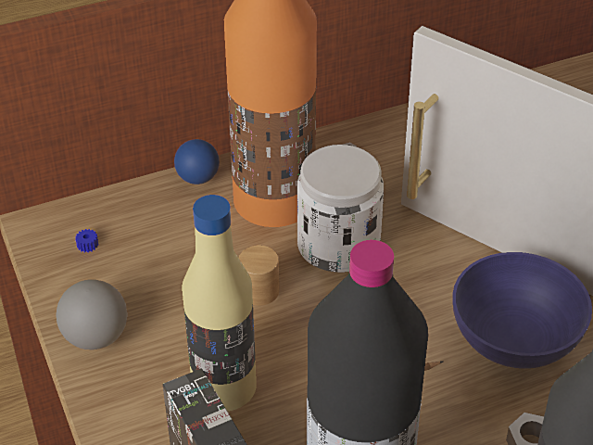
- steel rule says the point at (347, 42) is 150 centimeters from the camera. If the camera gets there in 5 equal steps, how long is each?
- 30 centimeters
